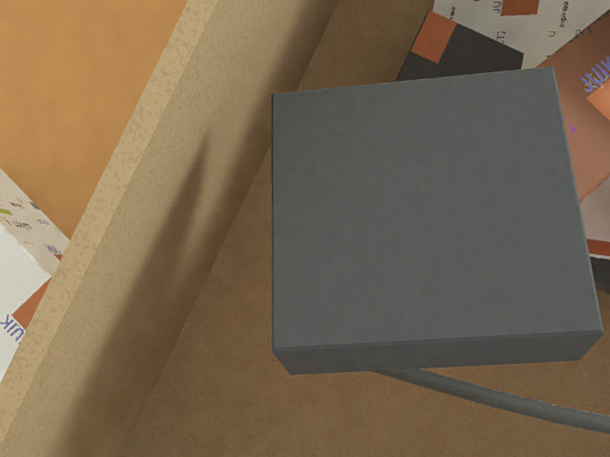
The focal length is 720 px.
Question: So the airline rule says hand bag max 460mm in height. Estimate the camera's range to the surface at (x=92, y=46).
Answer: Roughly 395mm.

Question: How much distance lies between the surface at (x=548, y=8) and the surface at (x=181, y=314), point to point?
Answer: They're about 229mm apart.

